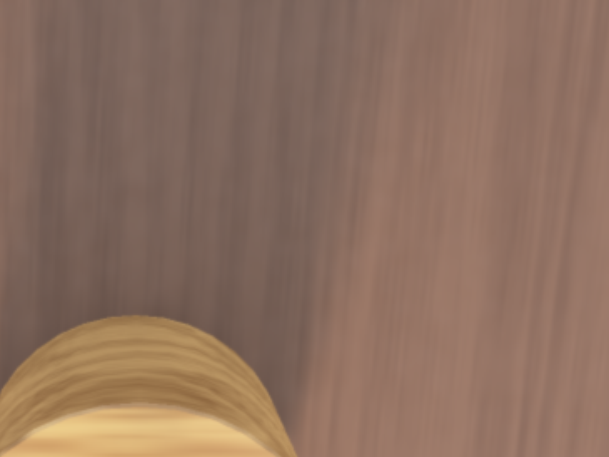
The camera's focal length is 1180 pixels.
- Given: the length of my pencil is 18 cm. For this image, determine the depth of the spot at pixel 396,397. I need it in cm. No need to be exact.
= 22
